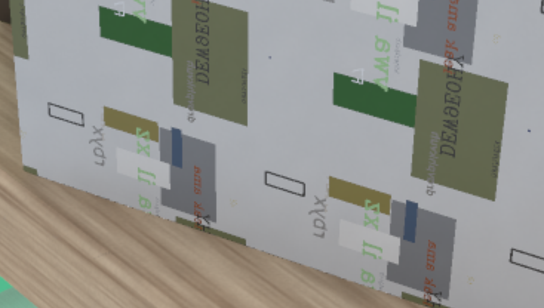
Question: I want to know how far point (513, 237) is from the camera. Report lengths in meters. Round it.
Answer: 0.27

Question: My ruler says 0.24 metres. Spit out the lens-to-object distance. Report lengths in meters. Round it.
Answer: 0.24

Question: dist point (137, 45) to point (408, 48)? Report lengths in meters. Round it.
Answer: 0.05

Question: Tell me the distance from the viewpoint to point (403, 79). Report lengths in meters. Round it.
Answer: 0.24

